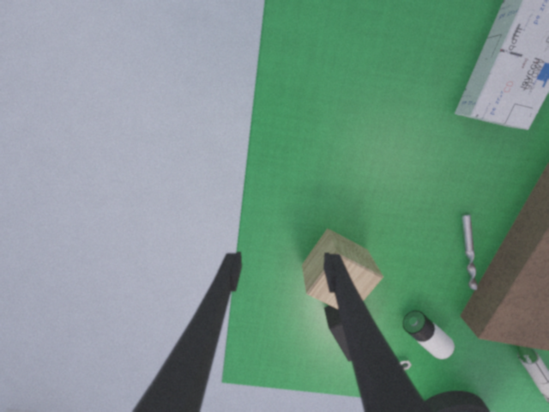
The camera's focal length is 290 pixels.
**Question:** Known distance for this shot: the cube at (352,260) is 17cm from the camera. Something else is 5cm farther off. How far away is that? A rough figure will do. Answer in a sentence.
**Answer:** Going by the figure you gave, it's 22cm.

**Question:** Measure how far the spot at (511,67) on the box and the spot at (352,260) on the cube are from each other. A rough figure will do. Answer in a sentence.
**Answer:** I get 13cm.

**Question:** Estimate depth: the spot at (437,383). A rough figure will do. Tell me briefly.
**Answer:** 25cm.

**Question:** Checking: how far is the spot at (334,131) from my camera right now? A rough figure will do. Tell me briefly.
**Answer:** 17cm from the camera.

